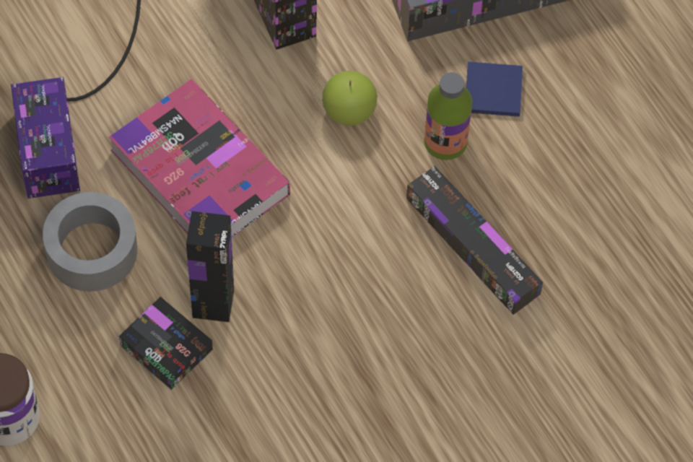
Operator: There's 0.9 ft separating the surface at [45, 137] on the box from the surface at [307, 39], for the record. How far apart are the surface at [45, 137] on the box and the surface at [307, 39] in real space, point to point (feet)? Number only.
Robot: 0.9
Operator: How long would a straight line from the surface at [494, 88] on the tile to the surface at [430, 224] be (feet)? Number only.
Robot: 0.5
